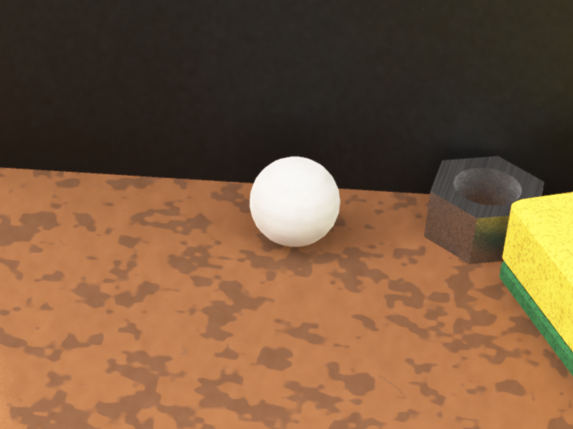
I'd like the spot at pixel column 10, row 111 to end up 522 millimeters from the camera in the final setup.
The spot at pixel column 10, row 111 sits 667 millimeters from the camera.
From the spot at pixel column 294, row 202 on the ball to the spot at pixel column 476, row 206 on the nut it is 56 millimeters.
